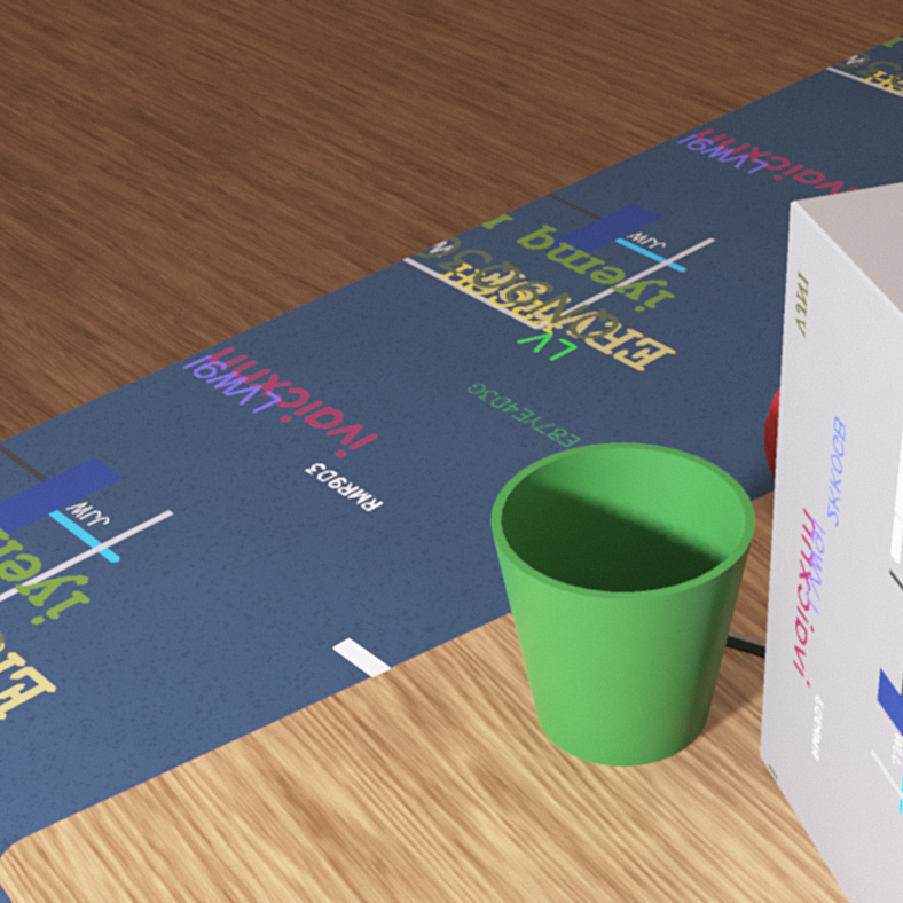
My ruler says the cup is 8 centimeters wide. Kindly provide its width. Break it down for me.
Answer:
Actual size ~ 8.0 cm (your figure)
No estimate is needed, so the answer is 8.0 cm.
